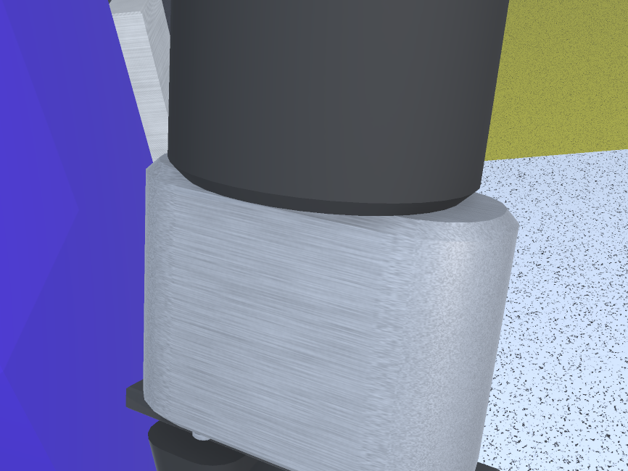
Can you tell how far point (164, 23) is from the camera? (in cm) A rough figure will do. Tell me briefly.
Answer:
Close to 159 centimetres.
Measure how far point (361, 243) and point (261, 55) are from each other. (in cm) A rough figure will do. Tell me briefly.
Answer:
About 4 centimetres apart.
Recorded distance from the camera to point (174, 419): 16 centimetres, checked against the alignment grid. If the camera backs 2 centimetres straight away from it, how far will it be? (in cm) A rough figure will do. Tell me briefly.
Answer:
It works out to 18 centimetres.
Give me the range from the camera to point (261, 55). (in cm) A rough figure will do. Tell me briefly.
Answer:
It's 12 centimetres away.
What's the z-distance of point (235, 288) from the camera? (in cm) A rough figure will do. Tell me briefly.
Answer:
It's 14 centimetres away.
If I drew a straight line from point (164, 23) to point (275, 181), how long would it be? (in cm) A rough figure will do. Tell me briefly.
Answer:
157 centimetres
